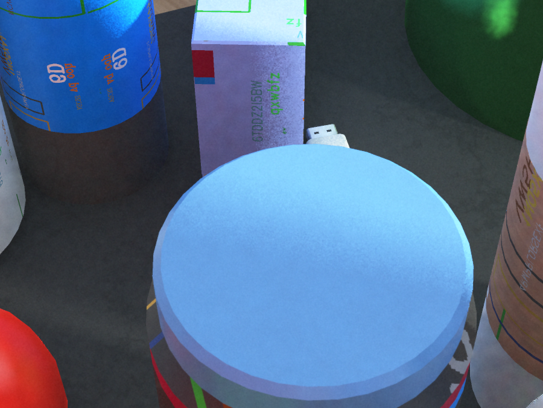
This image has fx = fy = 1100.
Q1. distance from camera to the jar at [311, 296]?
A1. 237 mm

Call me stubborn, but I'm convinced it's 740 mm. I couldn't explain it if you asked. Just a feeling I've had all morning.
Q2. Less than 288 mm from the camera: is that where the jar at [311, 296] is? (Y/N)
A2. Y

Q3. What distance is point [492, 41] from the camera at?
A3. 424 mm

